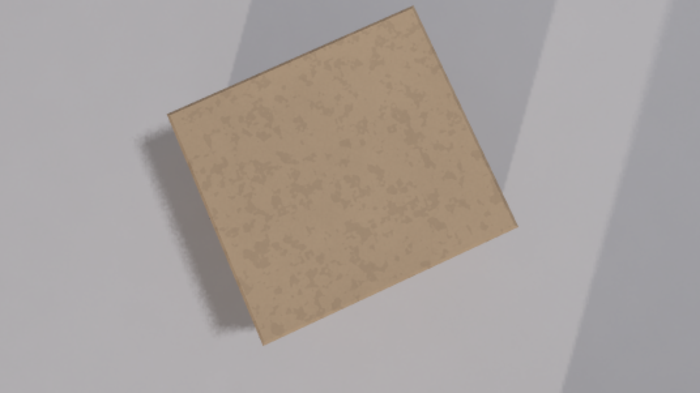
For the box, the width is 68 mm.
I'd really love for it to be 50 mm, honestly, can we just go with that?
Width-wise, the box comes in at 68 mm.
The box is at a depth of 217 mm.
